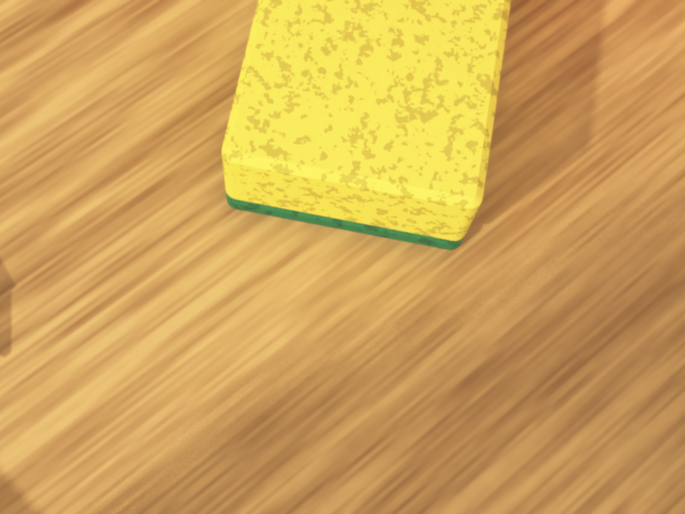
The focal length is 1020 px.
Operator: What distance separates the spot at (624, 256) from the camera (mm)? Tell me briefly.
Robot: 274 millimeters, roughly.
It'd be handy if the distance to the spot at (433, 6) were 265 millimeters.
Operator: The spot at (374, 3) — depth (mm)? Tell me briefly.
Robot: 258 millimeters from the camera.
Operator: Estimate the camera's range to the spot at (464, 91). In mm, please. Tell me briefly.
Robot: Roughly 252 millimeters.
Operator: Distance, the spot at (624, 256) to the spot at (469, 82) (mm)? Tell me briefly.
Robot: About 66 millimeters.
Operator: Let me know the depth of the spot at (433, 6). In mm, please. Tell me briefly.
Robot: Approximately 259 millimeters.
